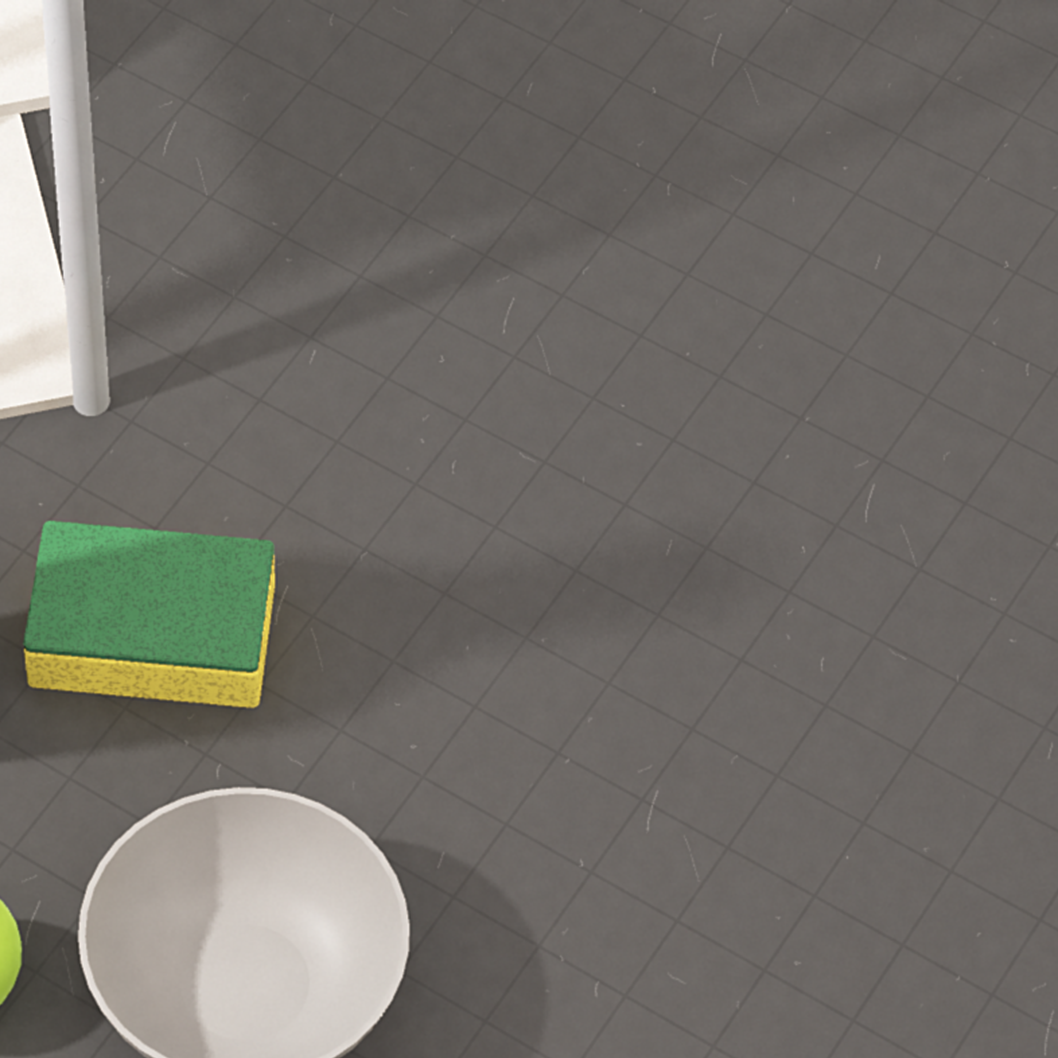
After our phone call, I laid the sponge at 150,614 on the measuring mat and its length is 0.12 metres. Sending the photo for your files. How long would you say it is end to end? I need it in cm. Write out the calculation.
Physical size = 12.0 cm (from the question)
No estimate is needed, so the answer is 12.0 cm.
